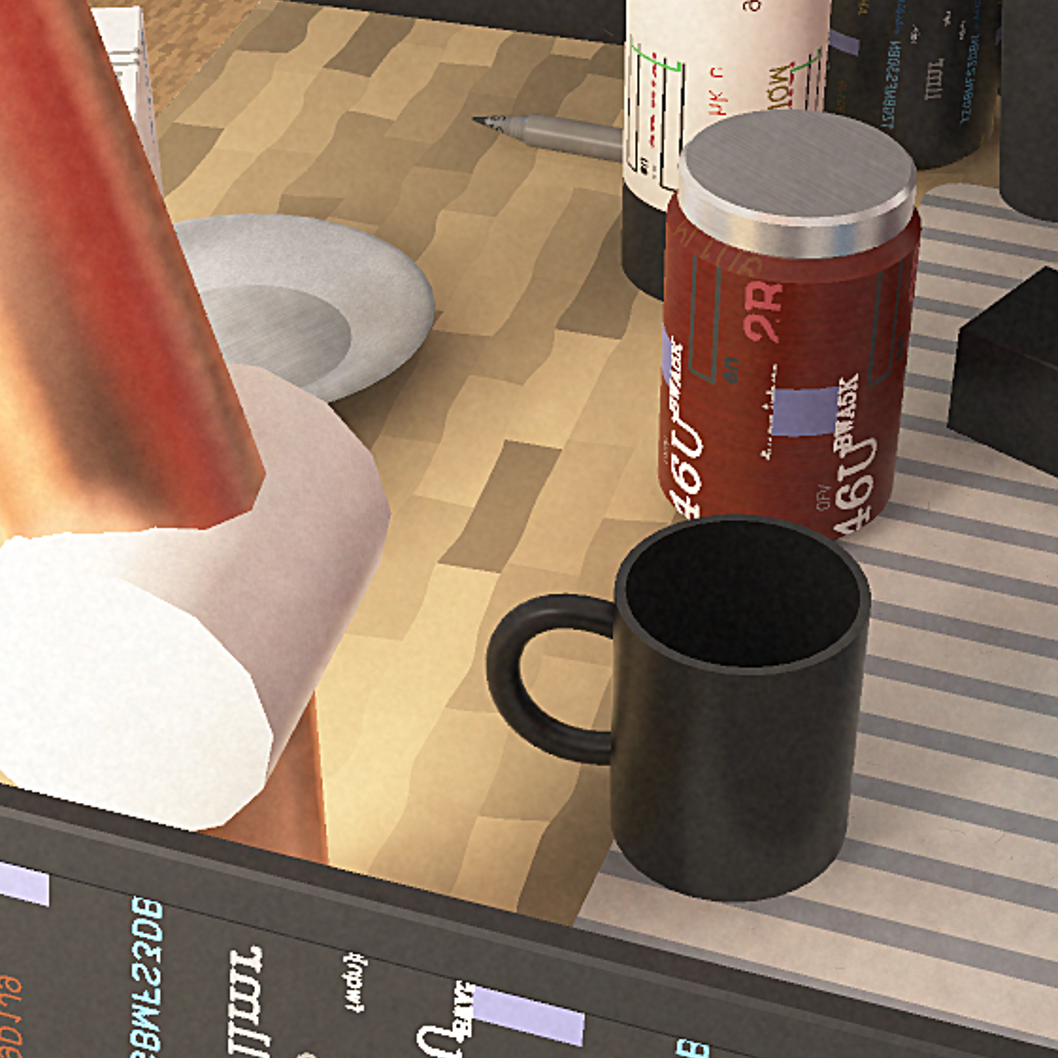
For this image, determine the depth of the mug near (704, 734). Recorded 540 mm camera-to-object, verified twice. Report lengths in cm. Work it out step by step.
Depth = 54.0 cm, as given
No estimate is needed, so the answer is 54.0 cm.
